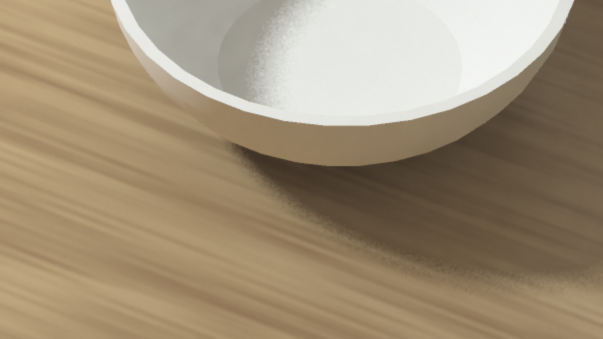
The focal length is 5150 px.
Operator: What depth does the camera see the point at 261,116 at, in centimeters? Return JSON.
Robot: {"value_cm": 110.1}
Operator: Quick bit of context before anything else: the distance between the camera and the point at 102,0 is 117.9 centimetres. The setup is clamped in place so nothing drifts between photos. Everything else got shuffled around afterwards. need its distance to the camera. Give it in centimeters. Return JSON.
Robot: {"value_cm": 117.9}
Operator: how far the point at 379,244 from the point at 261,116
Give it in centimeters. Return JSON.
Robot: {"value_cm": 4.4}
